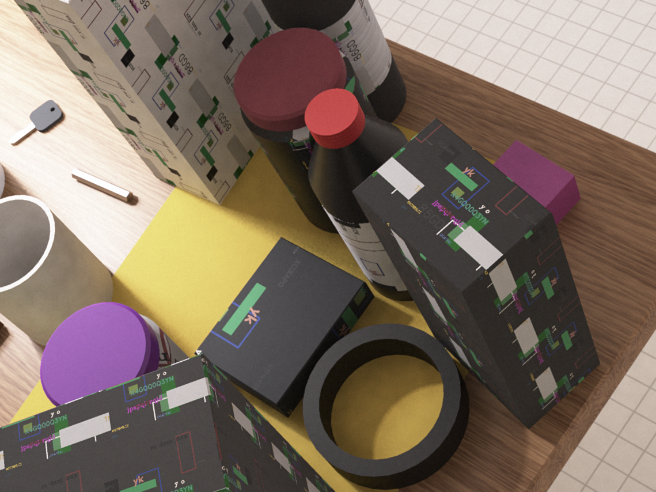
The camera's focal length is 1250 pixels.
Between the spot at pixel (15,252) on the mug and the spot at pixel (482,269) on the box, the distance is 40.3cm.
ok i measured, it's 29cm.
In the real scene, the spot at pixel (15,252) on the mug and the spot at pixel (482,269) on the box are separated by 29cm, point to point.
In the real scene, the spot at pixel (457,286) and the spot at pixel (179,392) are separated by 9.8cm, point to point.
